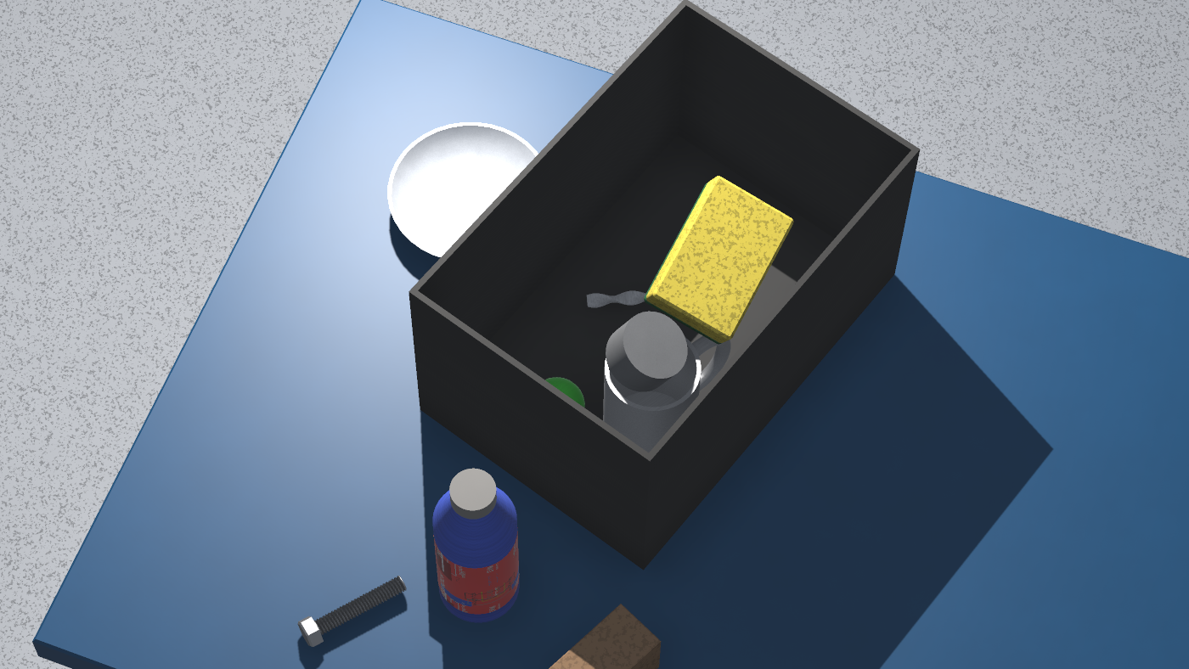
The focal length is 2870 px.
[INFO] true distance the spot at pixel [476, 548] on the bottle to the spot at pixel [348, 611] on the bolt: 0.13m
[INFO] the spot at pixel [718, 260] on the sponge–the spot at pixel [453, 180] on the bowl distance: 0.27m
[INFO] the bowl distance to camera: 2.12m
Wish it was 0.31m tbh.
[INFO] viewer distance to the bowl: 2.12m
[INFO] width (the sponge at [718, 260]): 0.07m
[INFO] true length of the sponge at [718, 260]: 0.1m
